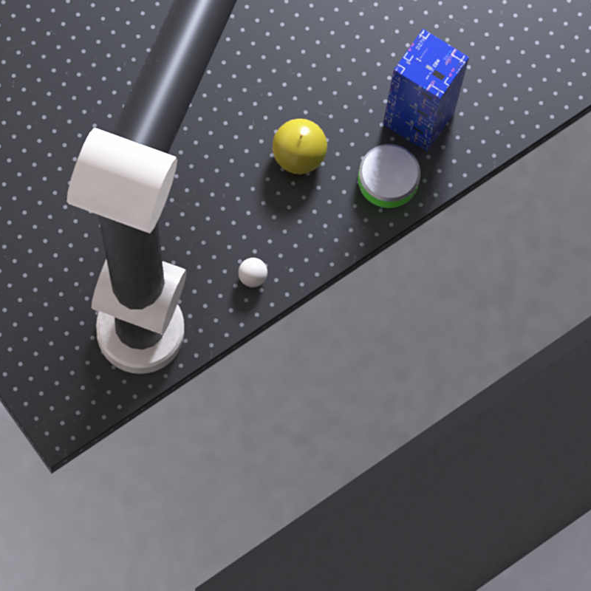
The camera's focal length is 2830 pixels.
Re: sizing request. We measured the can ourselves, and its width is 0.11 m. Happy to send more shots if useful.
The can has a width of 0.11 m.
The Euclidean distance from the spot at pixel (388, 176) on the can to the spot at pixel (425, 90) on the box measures 0.23 m.
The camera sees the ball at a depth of 5.08 m.
